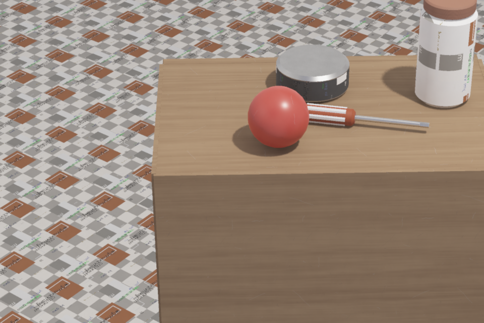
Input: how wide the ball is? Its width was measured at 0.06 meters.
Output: 0.06 meters.
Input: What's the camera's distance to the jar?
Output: Roughly 1.36 meters.
